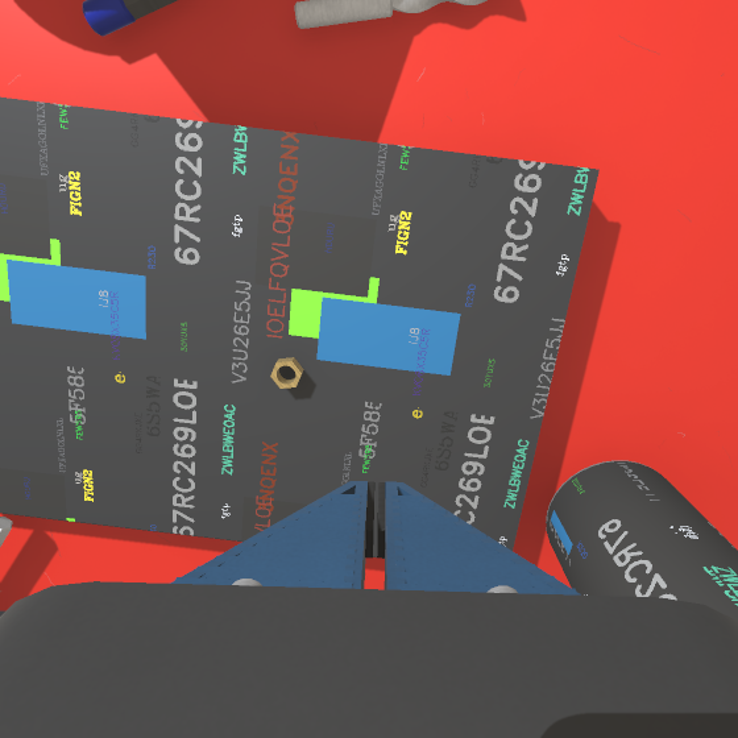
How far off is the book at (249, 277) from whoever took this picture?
I'd say 18.4 cm.
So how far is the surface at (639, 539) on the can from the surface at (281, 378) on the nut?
I'd say 12.8 cm.
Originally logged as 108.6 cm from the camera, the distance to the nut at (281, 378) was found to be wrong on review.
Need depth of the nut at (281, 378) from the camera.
Around 19.3 cm.
